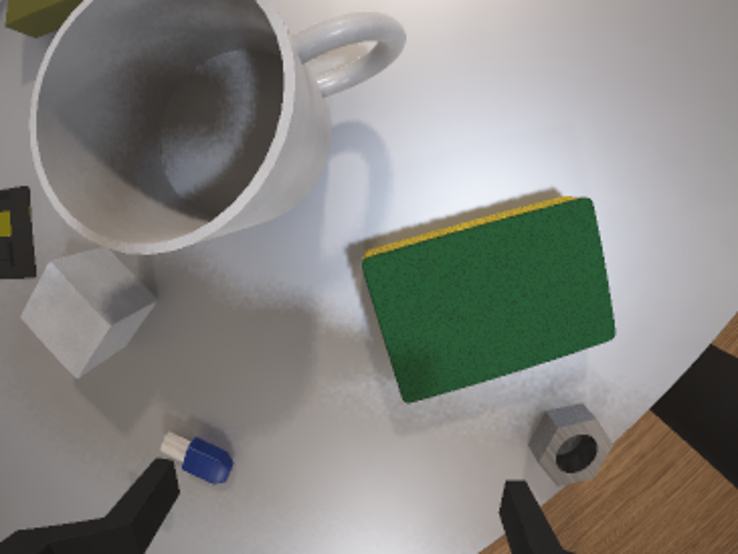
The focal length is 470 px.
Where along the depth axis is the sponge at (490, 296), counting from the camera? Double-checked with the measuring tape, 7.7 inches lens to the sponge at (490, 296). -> 7.7 inches
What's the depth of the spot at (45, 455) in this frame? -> 10 inches
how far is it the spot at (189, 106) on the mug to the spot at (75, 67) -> 3.2 inches
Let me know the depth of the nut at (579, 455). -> 9.2 inches
